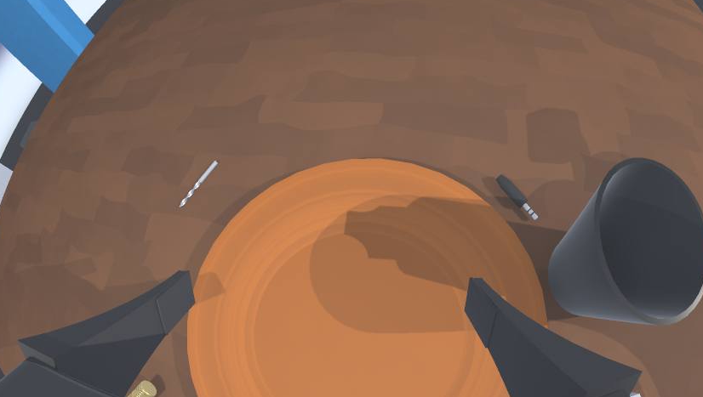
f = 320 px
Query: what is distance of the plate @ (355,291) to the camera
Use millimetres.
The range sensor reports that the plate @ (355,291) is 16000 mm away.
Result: About 206 mm, going by the photo. Is 16000 mm a typo?
